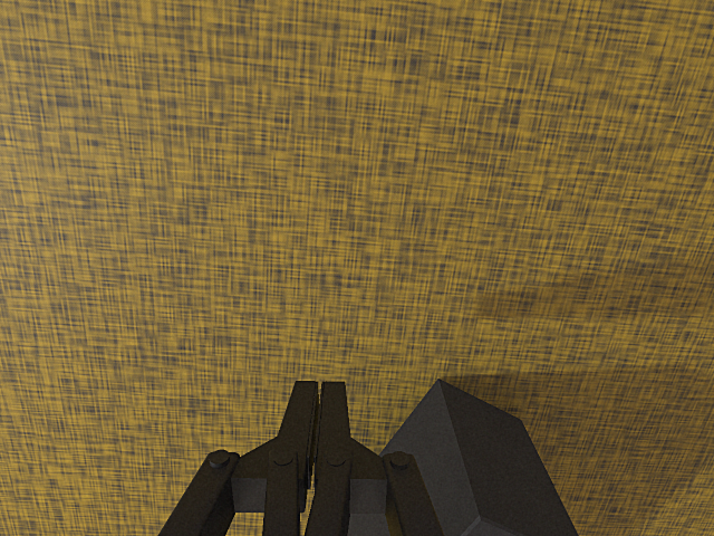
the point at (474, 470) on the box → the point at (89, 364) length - 6.1 inches.
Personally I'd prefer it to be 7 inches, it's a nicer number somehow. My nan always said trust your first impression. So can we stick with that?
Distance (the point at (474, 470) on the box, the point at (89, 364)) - 6.1 inches.
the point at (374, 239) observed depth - 7.1 inches.
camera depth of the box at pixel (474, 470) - 6.3 inches.
